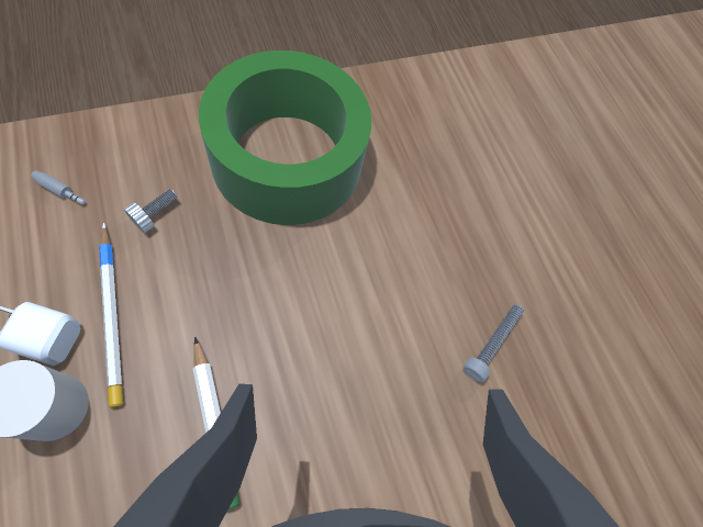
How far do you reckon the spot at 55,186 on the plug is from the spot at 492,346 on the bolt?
297 millimeters
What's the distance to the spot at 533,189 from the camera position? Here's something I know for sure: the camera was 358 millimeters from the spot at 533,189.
358 millimeters
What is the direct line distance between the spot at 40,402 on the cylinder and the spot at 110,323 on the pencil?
61 millimeters
